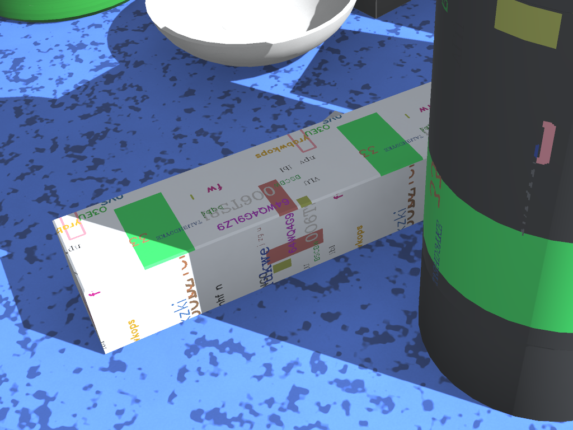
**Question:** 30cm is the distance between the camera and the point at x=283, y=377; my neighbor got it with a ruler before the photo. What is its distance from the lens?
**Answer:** 30cm

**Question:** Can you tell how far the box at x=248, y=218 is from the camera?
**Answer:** around 31cm

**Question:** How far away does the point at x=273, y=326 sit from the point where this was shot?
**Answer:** around 31.7cm

